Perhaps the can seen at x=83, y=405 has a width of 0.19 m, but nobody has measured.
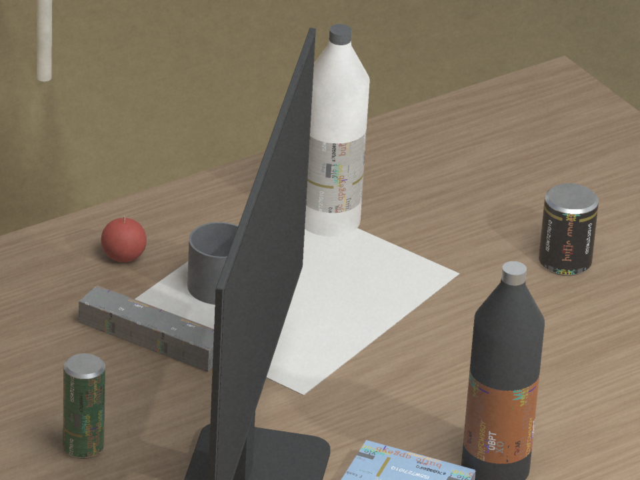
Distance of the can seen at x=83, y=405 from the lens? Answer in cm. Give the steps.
Physical size ≈ 5.2 cm
Opposite edges: (63, 405), (104, 406)
Size in the image = √((104 - 63)² + (406 - 405)²) = 41 px
Focal length ≈ 3590 px
Depth = focal length × physical size / size in the image = 3590 × 5.2 / 41 = 455.3 cm
